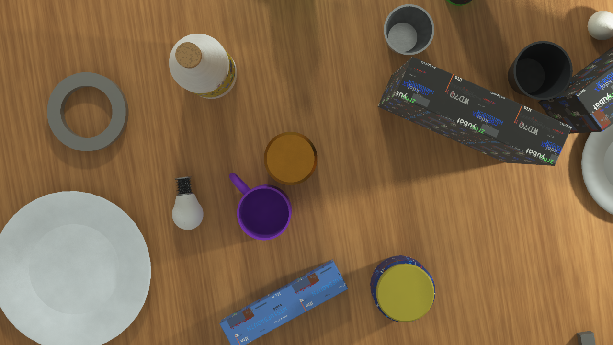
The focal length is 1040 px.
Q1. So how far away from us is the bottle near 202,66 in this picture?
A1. The camera depth at the bottle near 202,66 is 1.3 m.

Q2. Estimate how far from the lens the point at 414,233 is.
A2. The point at 414,233 has a depth from the camera of 1.55 m.

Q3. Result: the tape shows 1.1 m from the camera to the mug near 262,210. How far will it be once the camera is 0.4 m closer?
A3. That would be 0.7 m.

